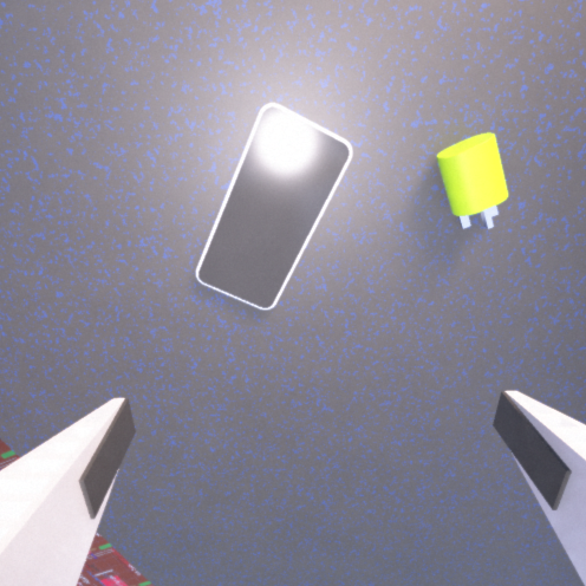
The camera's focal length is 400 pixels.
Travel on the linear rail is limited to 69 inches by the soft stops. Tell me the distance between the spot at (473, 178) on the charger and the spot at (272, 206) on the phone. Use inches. around 5.9 inches
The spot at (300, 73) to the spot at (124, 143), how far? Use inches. around 5.7 inches
